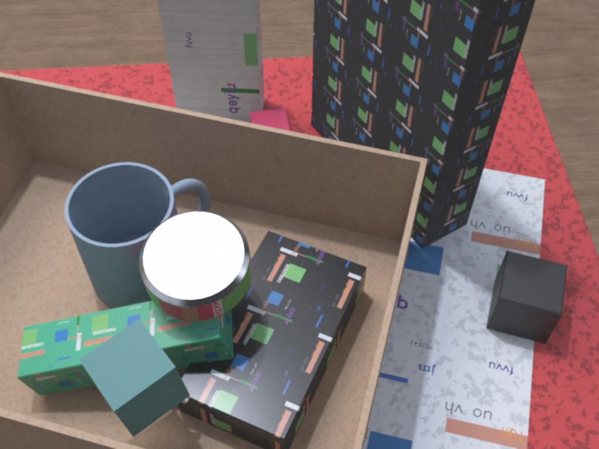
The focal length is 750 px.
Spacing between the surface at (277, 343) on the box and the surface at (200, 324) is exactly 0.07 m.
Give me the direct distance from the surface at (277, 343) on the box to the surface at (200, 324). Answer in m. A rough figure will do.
0.07 m, as you mentioned.

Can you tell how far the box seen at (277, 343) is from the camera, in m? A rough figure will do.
That's 0.62 m.

